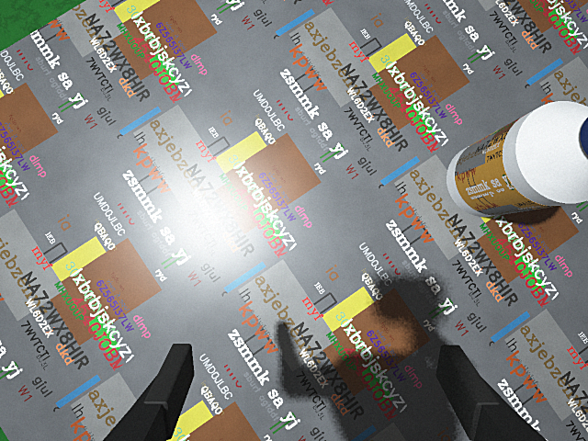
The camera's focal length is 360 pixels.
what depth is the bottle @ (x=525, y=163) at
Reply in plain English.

21 centimeters.

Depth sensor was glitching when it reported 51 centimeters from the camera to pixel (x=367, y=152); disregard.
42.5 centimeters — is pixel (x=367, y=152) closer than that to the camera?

Yes.

